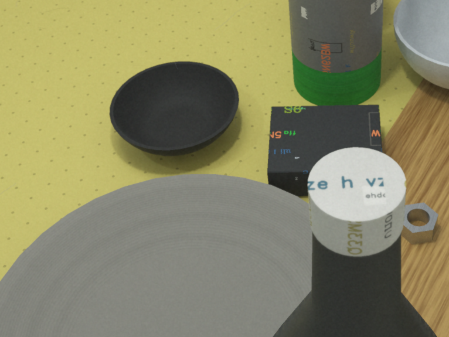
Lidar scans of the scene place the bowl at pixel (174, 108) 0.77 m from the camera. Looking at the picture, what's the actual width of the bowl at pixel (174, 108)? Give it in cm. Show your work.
Depth = 77.0 cm, as given
Edge pixels: (109, 109), (237, 109)
Size in pixels = 237 - 109 = 128 px
Focal length ≈ 860 px
Actual size = depth * size in pixels / focal length = 77.0 * 128 / 860 = 11.5 cm
